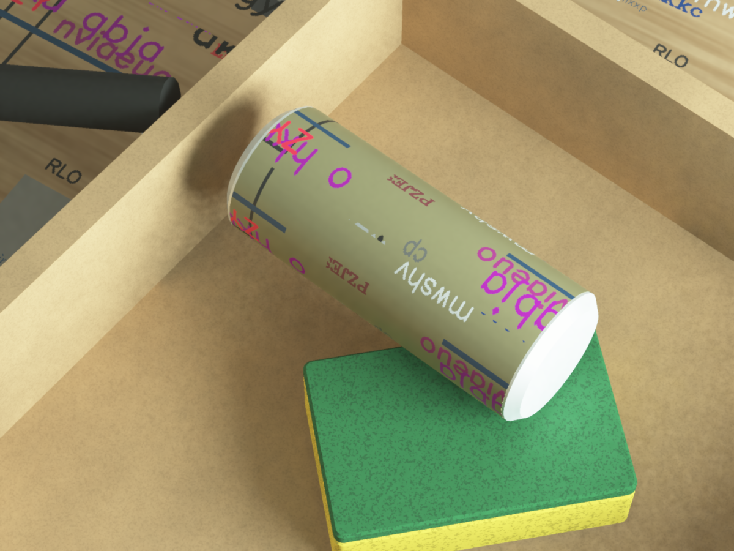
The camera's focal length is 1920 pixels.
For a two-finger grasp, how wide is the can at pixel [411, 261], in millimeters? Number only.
52
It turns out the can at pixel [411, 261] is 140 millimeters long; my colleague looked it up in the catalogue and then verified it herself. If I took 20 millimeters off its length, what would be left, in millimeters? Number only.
120
